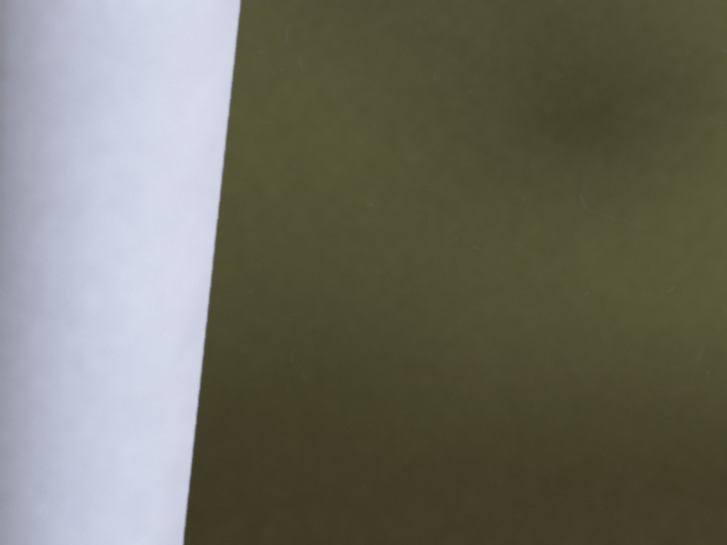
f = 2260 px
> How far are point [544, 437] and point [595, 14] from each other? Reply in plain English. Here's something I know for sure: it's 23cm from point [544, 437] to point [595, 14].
It comes to 23cm.
